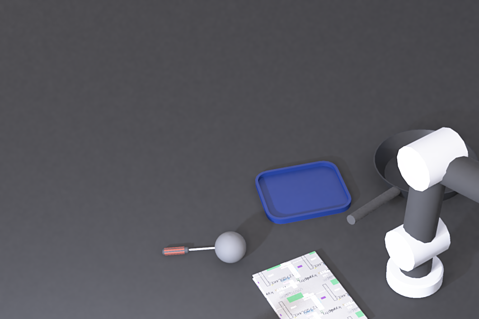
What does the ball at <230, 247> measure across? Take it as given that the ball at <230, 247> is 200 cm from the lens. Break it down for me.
Distance from the camera ≈ 200.0 cm (as stated)
Edges: (214, 247), (246, 247)
Size in pixels = 246 - 214 = 32 px
Focal length ≈ 980 px
True size = distance from the camera * size in pixels / focal length = 200.0 * 32 / 980 = 6.5 cm
